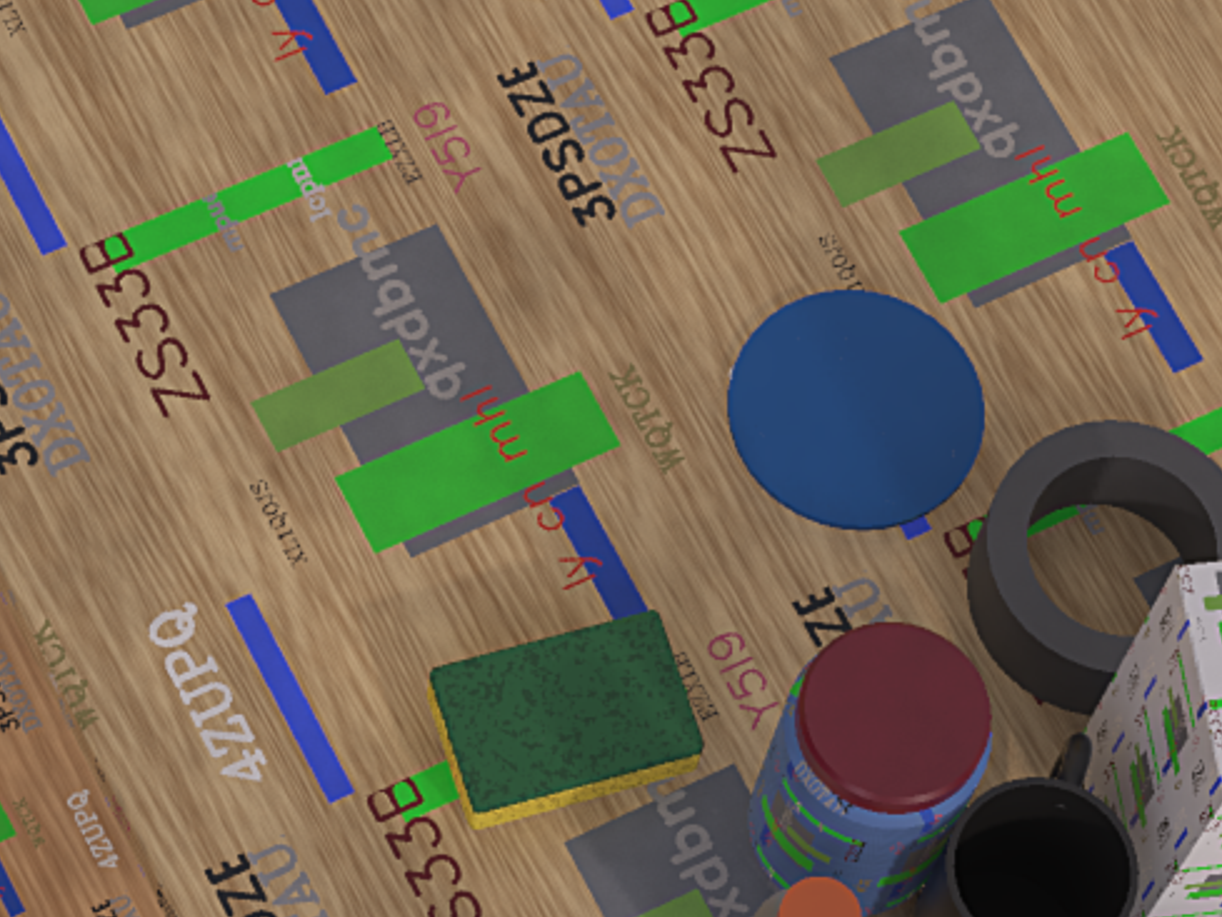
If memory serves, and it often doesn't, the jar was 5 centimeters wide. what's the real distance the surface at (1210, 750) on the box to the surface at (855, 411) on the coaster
~29 centimeters
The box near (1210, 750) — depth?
~165 centimeters
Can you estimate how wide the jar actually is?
~8 centimeters
